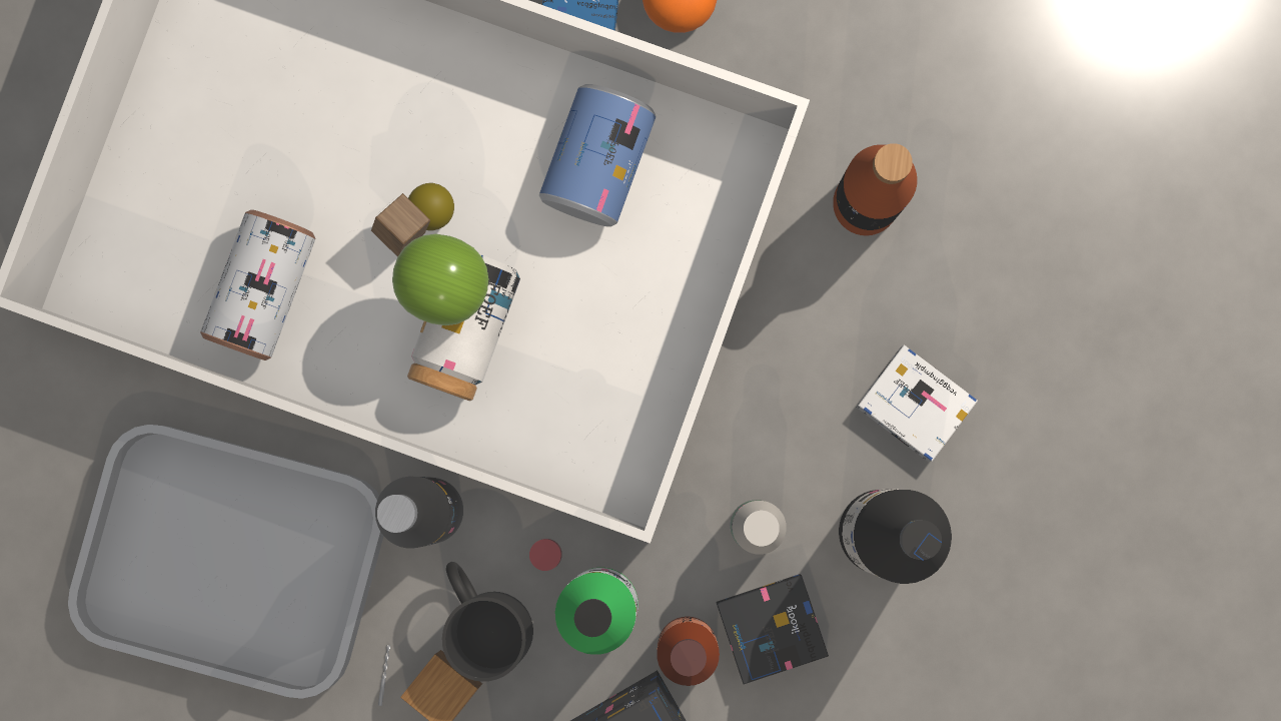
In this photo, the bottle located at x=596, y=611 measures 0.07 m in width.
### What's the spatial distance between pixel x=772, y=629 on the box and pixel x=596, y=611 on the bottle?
Straight line: 0.24 m.

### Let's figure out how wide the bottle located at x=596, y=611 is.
0.07 m

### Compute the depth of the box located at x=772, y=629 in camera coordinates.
The depth is 1.93 m.

